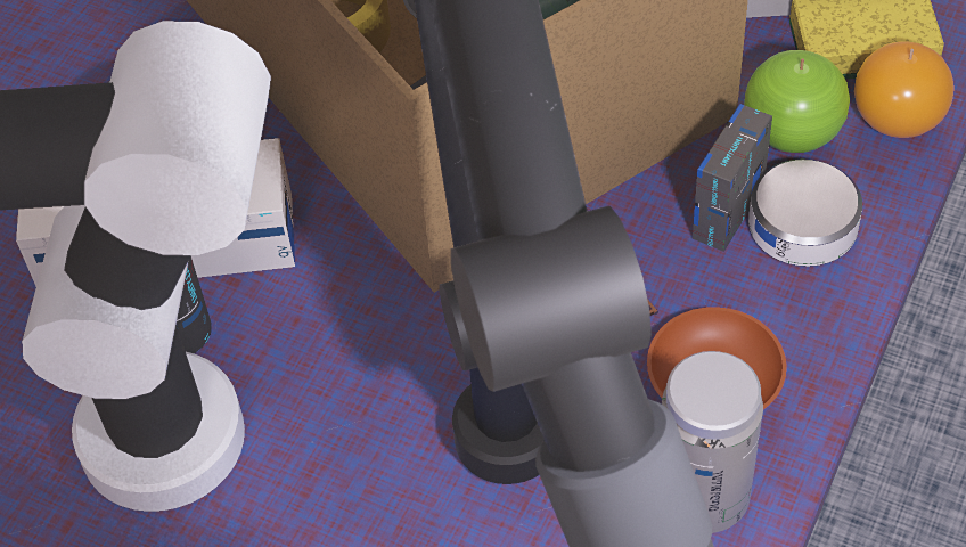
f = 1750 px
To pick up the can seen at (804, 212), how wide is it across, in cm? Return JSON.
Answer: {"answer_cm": 8.3}
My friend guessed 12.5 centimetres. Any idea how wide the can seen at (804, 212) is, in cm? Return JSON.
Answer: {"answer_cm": 8.3}
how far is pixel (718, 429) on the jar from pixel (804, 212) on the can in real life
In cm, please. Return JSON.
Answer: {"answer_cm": 28.9}
